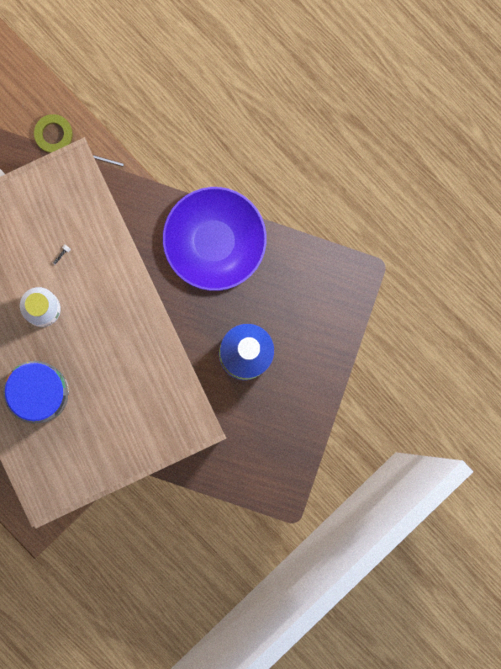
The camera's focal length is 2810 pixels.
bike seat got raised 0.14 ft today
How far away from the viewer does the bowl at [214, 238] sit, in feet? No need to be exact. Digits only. 14
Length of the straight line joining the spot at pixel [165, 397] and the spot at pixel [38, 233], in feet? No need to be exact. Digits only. 1
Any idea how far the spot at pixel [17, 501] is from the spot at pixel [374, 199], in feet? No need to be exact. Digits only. 3
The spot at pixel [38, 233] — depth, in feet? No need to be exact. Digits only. 12
